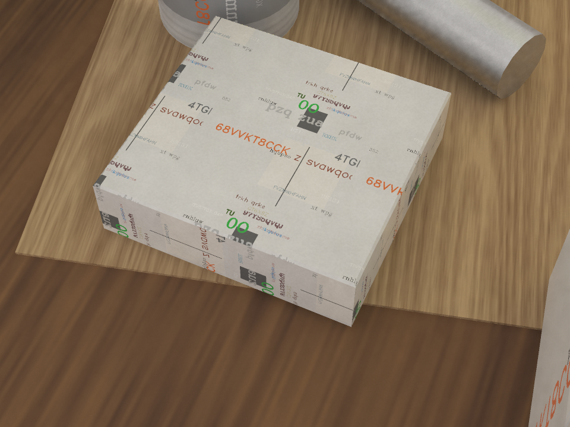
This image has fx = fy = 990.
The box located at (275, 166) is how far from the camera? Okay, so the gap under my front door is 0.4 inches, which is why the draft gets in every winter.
roughly 12.3 inches
